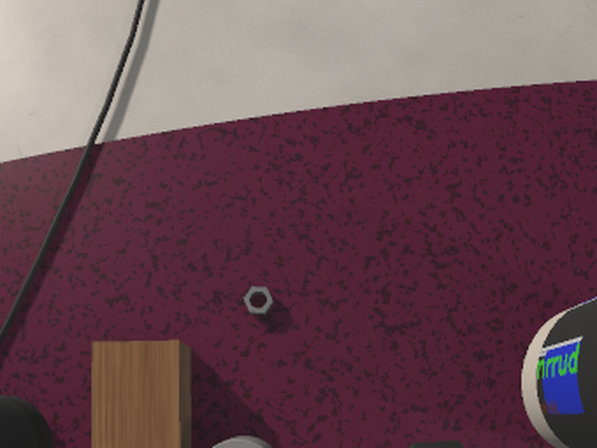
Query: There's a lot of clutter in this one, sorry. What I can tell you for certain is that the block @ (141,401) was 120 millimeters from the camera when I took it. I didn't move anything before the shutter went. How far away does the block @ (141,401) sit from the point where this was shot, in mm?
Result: 120 millimeters.
